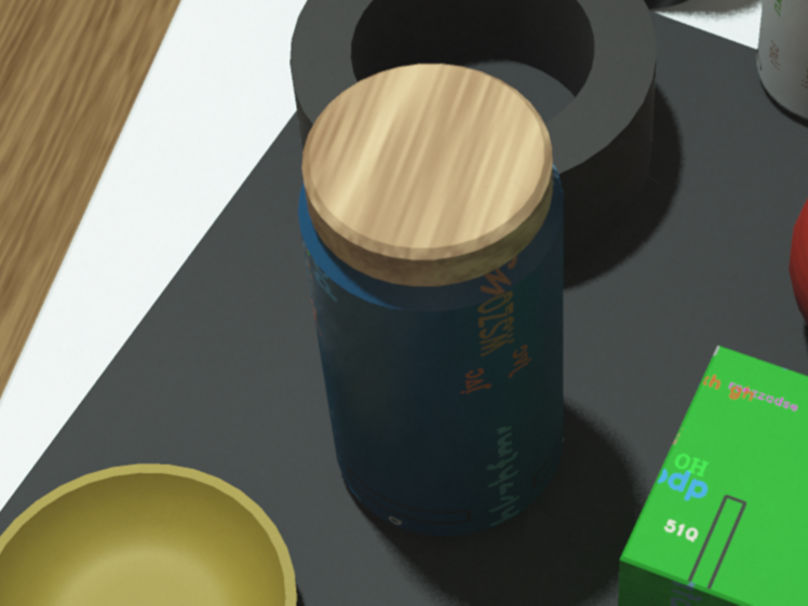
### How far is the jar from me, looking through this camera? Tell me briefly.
The camera sees the jar at a depth of 540 mm.

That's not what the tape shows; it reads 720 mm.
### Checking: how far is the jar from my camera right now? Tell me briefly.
Relative to the camera, the jar sits at a depth of 720 mm.

